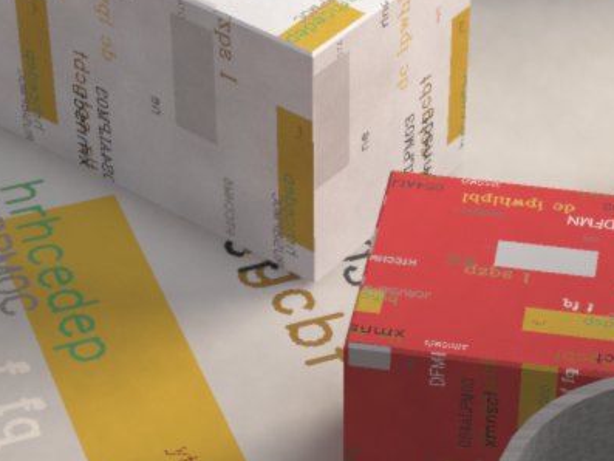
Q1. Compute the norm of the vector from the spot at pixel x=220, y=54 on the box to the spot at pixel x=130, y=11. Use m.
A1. roughly 0.03m

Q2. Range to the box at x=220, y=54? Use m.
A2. Estimated at 0.562m.

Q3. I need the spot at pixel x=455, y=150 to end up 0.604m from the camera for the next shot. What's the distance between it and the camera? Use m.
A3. Its depth is about 0.619m.

